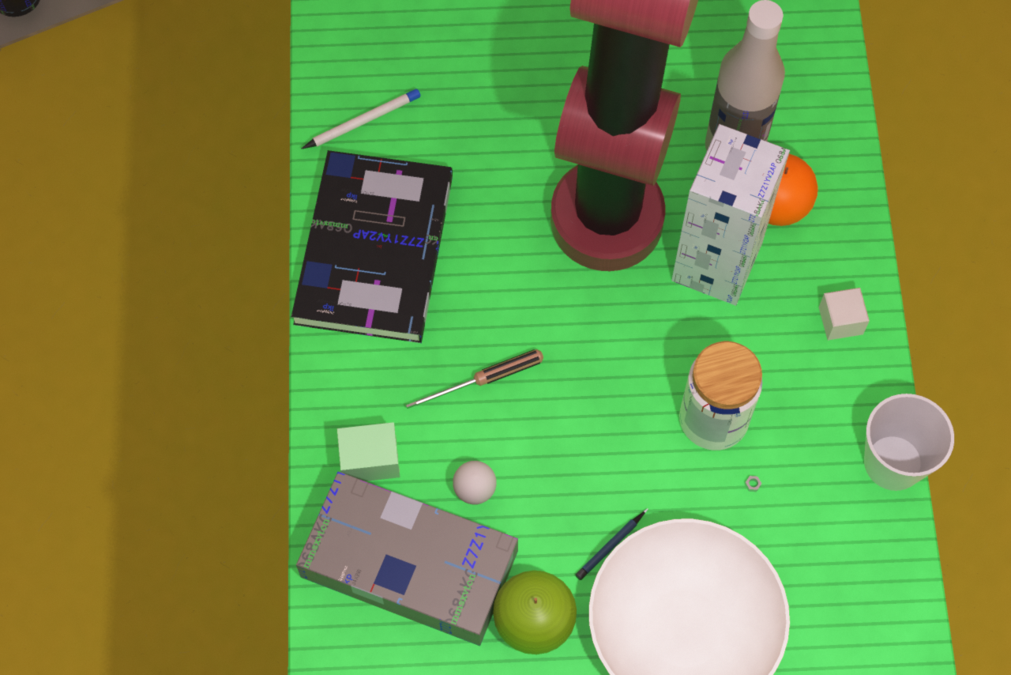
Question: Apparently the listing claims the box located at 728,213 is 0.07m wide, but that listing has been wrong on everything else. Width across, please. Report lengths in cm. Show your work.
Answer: Distance ≈ 158.2 cm
Edges: (688, 200), (766, 229)
Apparent span = sqrt((766 - 688)^2 + (229 - 200)^2) = 83 px
Focal length ≈ 1790 px
True span = distance * apparent span / focal length = 158.2 * 83 / 1790 = 7.3 cm
